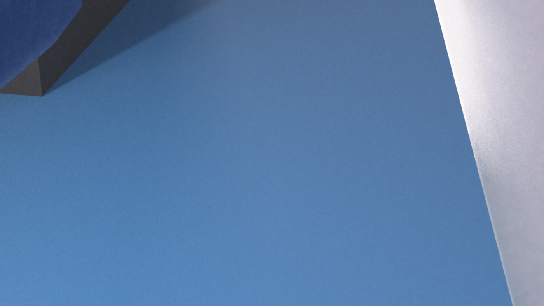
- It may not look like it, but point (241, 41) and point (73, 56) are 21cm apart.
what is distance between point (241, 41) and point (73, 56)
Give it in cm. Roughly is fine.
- 21cm
